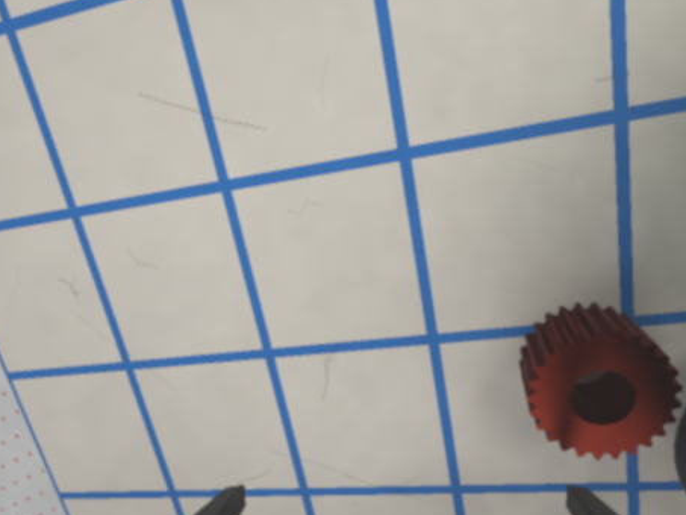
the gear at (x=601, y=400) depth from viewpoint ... 103 millimeters
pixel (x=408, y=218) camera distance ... 118 millimeters
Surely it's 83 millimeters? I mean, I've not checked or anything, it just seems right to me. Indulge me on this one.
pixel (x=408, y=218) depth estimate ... 118 millimeters
